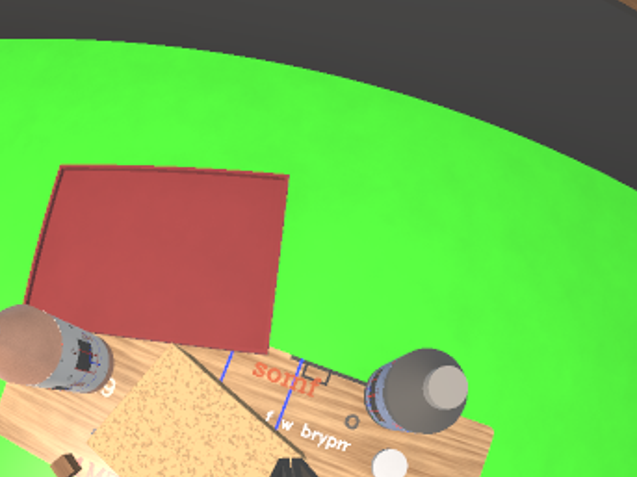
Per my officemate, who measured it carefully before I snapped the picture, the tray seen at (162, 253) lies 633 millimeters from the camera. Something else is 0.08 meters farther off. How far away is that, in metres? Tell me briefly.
Going by the figure you gave, it's 0.713 meters.
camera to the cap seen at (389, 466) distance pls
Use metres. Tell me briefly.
0.536 meters.
